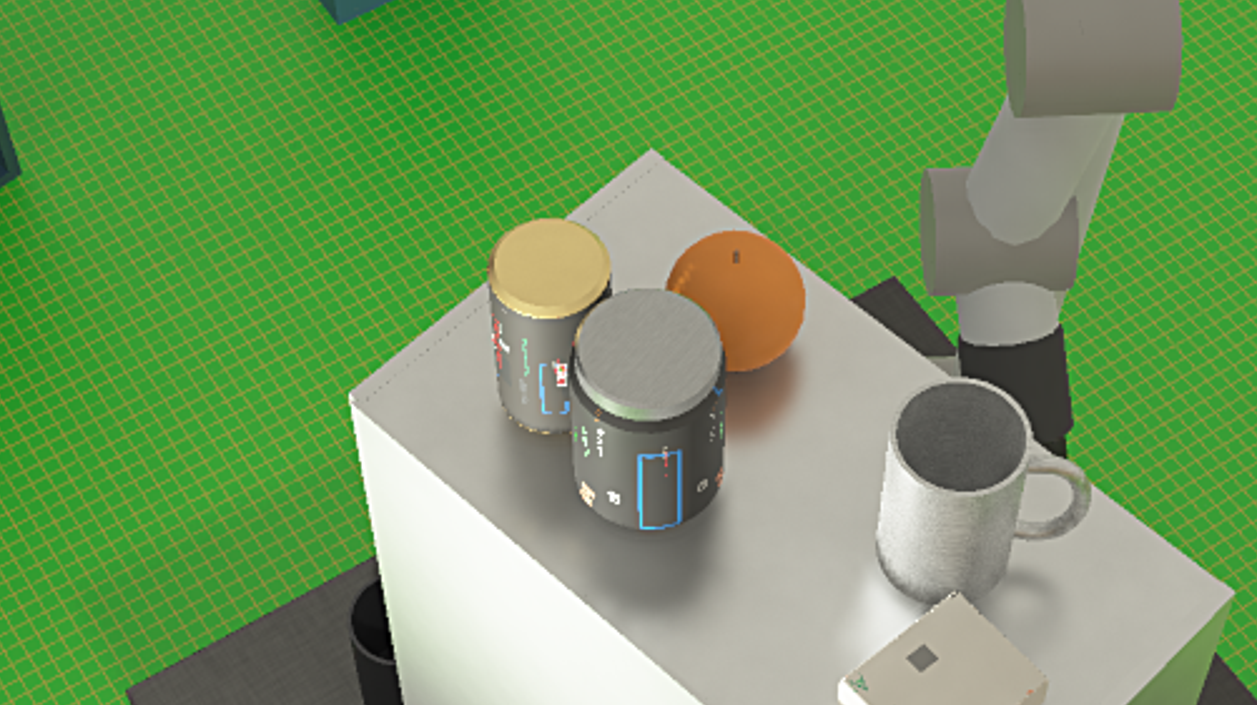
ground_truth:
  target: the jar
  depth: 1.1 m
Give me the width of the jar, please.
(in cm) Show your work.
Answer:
Distance = 110.0 cm (as stated)
Opposite edges: (570, 408), (723, 408)
Apparent span = 723 − 570 = 153 px
Focal length ≈ 2720 px
Physical span = distance × apparent span / focal length = 110.0 × 153 / 2720 = 6.2 cm
